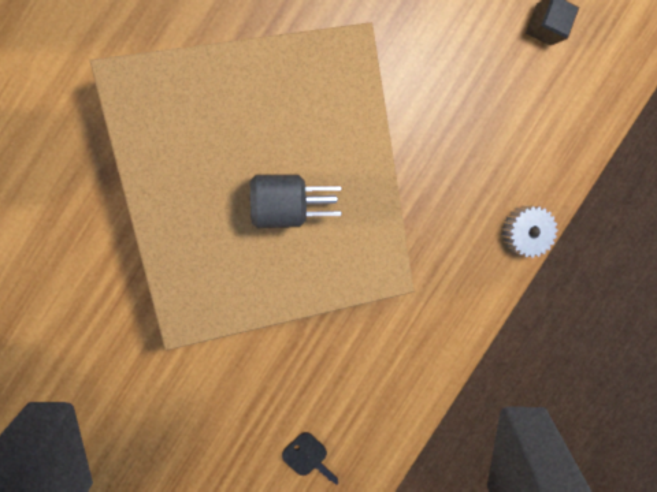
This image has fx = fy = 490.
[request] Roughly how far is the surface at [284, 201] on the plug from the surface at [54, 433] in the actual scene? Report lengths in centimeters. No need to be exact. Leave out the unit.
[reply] 16
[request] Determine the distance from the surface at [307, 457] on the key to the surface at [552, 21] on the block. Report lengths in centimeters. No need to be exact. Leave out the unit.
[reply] 32
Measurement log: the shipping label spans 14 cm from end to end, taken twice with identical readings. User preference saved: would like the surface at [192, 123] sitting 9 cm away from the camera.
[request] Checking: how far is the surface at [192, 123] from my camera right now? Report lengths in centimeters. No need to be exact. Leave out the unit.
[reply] 25
